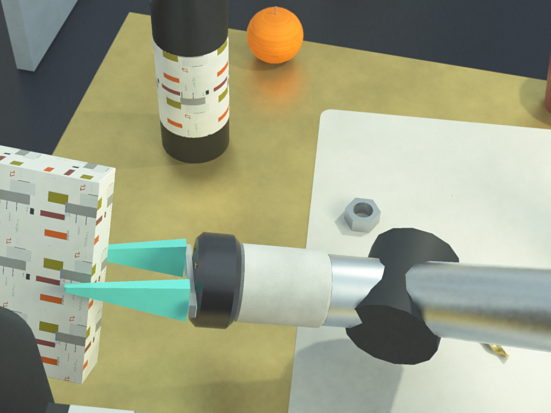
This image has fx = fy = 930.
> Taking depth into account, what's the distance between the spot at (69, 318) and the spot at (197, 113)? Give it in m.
0.307 m
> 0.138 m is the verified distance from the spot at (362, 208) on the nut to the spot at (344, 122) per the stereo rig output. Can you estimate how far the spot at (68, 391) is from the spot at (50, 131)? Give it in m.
1.315 m
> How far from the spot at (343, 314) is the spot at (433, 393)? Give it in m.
0.141 m
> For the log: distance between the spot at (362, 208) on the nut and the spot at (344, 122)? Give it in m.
0.138 m
